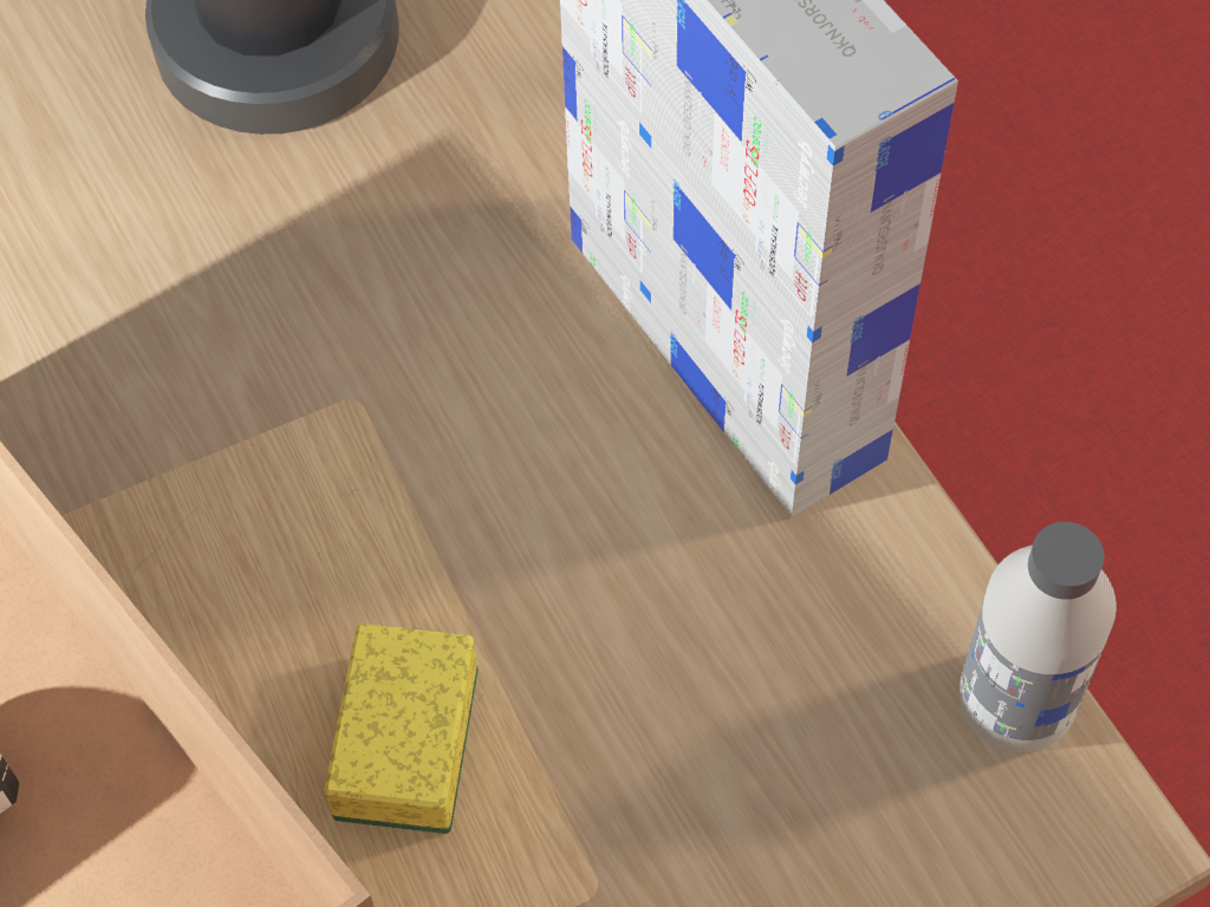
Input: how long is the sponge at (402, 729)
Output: roughly 3.6 inches
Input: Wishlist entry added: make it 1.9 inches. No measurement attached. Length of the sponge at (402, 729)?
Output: roughly 3.6 inches
